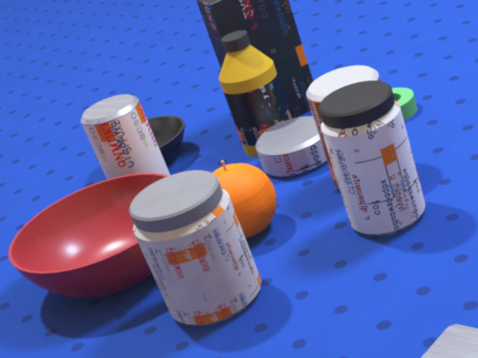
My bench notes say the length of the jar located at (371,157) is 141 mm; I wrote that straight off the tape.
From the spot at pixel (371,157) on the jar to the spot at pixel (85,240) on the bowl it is 350 mm.
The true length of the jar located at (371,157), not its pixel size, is 141 mm.
